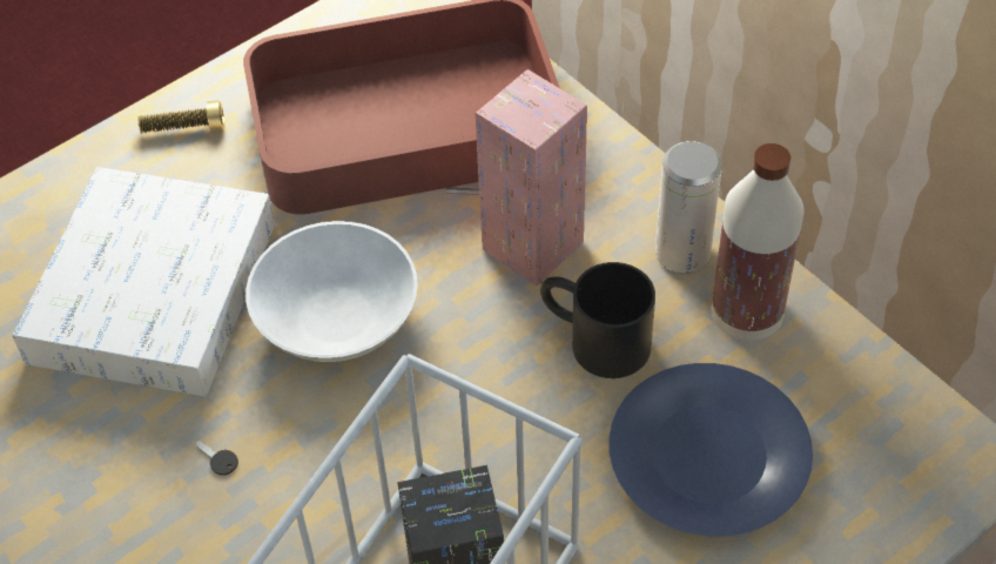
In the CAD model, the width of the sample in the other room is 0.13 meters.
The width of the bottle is 0.07 meters.
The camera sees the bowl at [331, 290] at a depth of 1.53 meters.
